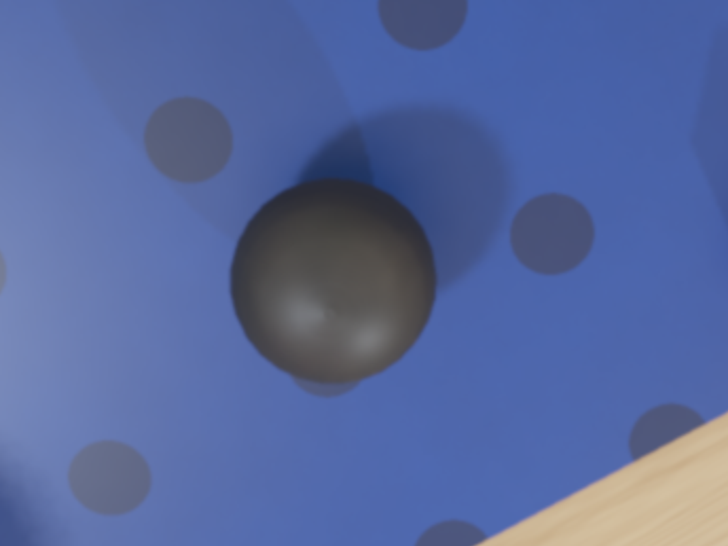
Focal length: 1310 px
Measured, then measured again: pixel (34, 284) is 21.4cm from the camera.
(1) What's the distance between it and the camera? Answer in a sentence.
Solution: The range from the camera to pixel (34, 284) is 21.4cm.
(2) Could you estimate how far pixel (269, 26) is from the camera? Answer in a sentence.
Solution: The camera is separated from pixel (269, 26) by 20.1cm.
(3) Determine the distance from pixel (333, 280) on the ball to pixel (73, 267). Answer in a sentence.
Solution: The vector from pixel (333, 280) on the ball to pixel (73, 267) has a length of 5.3cm.
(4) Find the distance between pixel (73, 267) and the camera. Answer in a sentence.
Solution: The z-distance from the camera to pixel (73, 267) is 21.3cm.
